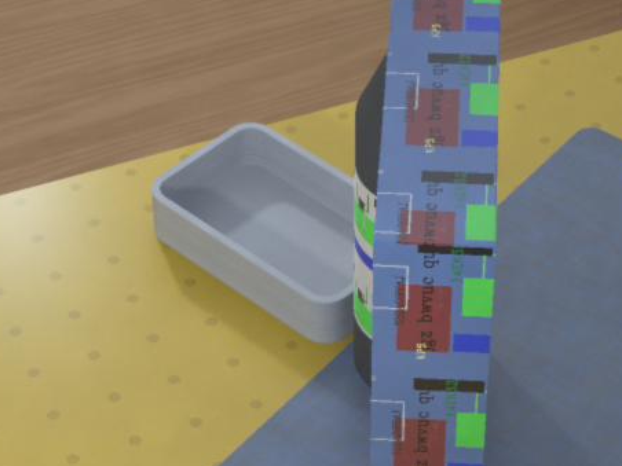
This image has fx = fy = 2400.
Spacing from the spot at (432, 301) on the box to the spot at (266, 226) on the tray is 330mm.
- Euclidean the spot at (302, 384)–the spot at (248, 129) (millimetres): 149
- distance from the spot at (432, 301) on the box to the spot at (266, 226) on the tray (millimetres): 330
